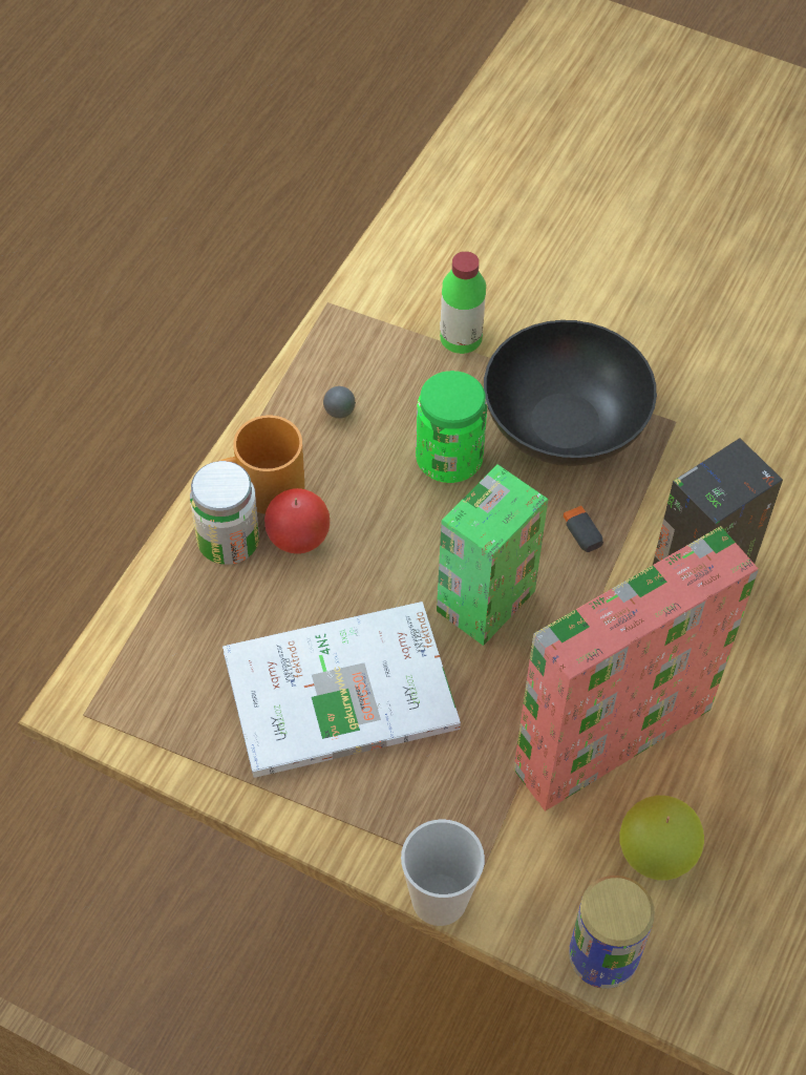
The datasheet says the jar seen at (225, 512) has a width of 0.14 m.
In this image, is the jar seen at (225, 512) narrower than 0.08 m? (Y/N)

N

